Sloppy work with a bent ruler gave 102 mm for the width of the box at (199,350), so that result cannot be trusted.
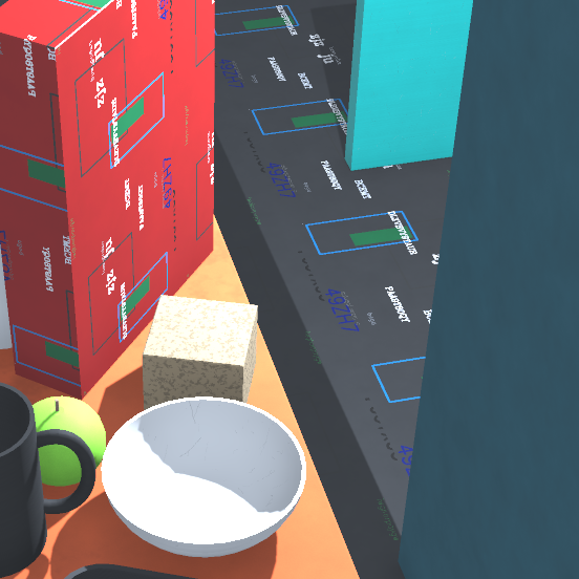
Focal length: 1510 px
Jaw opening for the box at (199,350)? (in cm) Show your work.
Distance from the camera: about 109.5 cm
Opposite edges: (143, 352), (255, 356)
Apparent size = sqrt((255 - 143)^2 + (356 - 352)^2) = 112 px
Real size = distance from the camera * apparent size / focal length = 109.5 * 112 / 1510 = 8.1 cm
